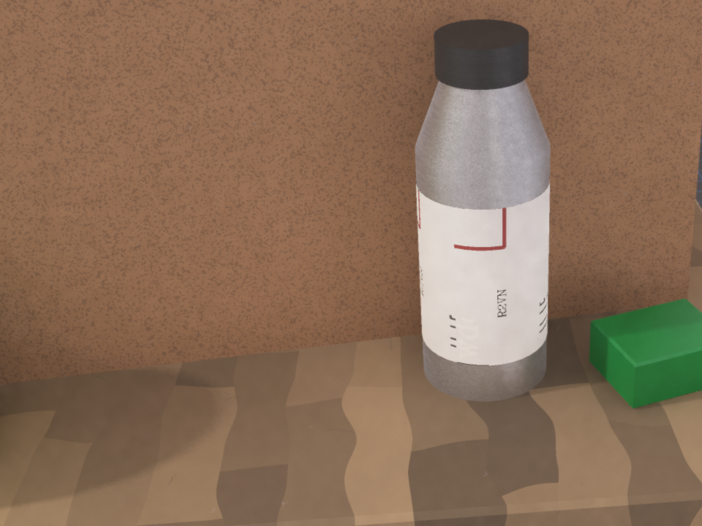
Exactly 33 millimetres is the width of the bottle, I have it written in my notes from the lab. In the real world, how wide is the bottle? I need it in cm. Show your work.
True size = 3.3 cm, as given
There's nothing to calculate: the width is 3.3 cm.
